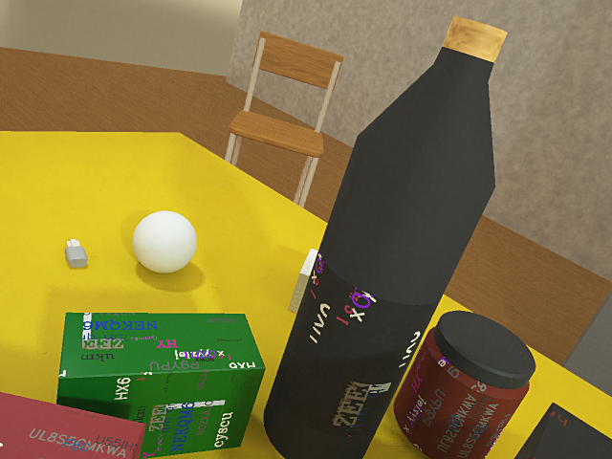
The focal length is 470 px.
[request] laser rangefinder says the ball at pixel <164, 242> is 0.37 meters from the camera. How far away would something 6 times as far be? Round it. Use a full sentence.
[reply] It works out to 2.22 meters.
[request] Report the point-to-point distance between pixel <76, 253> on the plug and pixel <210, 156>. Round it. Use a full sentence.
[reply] The straight-line distance between pixel <76, 253> on the plug and pixel <210, 156> is 0.36 meters.
